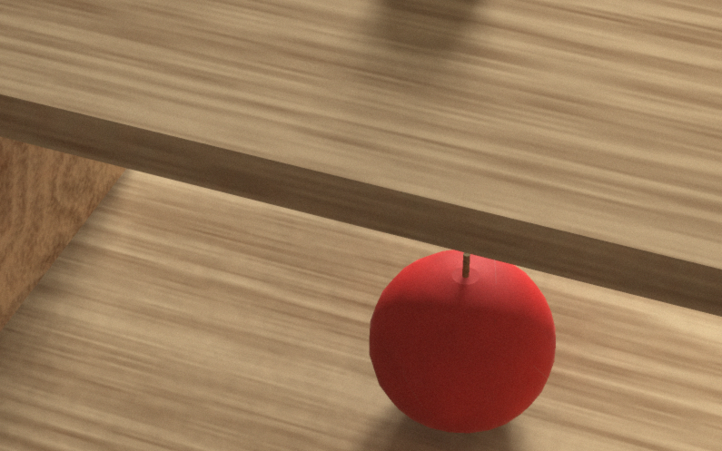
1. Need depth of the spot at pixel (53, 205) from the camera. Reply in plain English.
About 84.4 cm.
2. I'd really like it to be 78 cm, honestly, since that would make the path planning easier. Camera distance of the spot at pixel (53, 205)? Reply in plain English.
The camera is 84.4 cm from the spot at pixel (53, 205).
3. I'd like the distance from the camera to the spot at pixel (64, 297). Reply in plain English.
It's roughly 84.1 cm from the lens.
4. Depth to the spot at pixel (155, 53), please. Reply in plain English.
About 61.6 cm from the camera.
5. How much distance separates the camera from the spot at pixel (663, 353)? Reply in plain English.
Around 81.9 cm.
